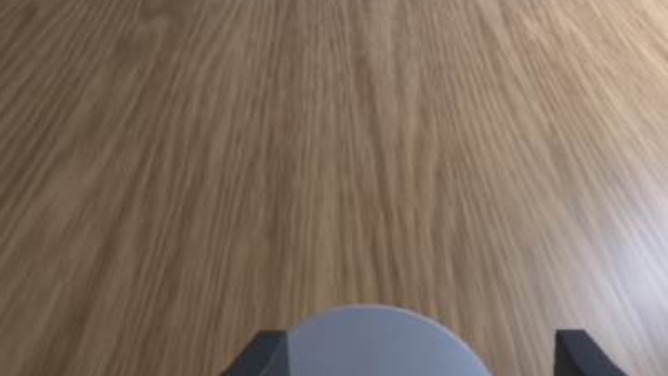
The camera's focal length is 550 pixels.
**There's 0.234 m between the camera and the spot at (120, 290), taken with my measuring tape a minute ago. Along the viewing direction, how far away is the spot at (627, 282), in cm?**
around 24.6 cm

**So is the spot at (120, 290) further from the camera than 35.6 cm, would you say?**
no

